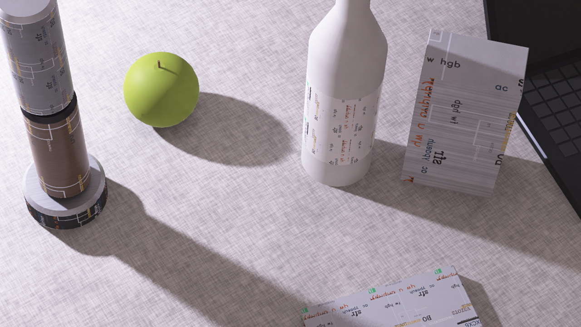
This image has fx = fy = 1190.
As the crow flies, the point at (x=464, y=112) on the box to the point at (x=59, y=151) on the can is 393 mm.
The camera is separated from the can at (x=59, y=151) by 1134 mm.
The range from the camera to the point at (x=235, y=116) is 1316 mm.
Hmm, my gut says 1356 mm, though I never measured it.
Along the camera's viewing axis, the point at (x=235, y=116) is 1316 mm out.
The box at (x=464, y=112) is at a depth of 1157 mm.
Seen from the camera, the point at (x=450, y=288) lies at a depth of 1183 mm.
